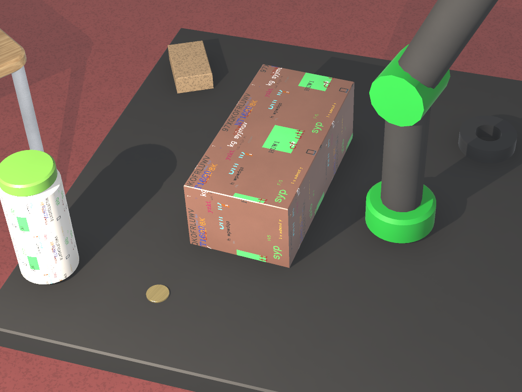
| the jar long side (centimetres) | 14.5 |
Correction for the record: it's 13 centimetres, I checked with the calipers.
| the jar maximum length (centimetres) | 13 |
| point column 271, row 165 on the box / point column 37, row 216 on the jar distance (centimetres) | 21.9 |
